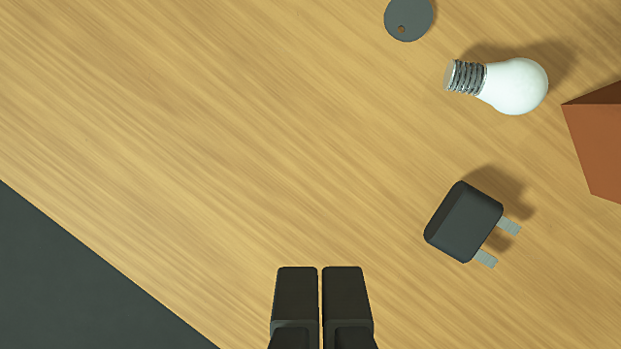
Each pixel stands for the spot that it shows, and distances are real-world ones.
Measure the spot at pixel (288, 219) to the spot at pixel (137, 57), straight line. 12.7 cm
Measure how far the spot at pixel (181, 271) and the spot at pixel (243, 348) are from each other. 6.2 cm
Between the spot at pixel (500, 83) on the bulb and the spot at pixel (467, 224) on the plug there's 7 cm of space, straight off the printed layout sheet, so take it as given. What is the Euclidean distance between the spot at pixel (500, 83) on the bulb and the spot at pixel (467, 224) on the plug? 7 cm
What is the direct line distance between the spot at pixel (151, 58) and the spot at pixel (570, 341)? 28.3 cm
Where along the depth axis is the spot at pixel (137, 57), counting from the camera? 22.8 cm
